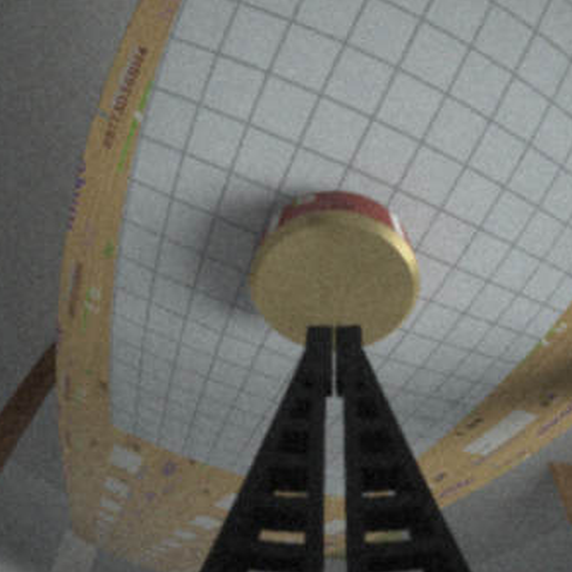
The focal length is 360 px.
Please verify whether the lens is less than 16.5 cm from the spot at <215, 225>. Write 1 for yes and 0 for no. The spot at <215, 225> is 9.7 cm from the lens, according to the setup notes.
1
